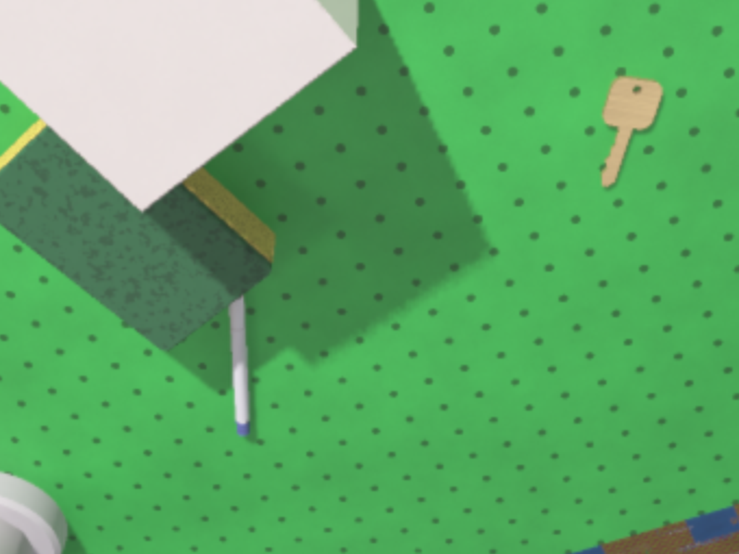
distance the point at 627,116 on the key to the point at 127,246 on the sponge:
22.8 cm
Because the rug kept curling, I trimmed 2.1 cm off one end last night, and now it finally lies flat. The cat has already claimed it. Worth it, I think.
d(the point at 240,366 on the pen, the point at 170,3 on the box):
23.2 cm
